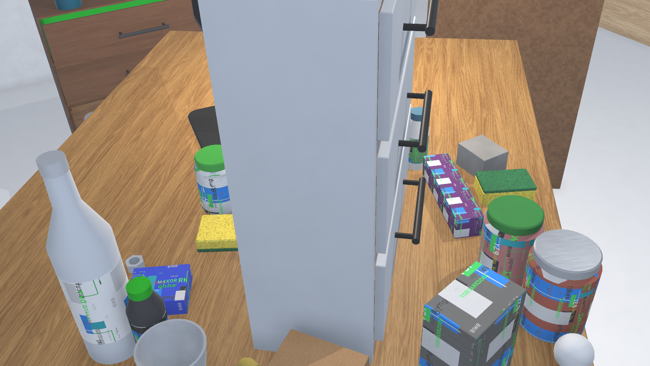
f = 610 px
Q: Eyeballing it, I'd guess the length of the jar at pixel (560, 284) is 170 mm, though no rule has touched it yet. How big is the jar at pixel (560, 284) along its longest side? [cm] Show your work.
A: Distance from the camera ≈ 78.3 cm
Edges: (545, 341), (573, 231)
Size in pixels = √((573 − 545)² + (341 − 231)²) = 114 px
Actual size = distance from the camera × size in pixels / focal length = 78.3 × 114 / 610 = 14.6 cm
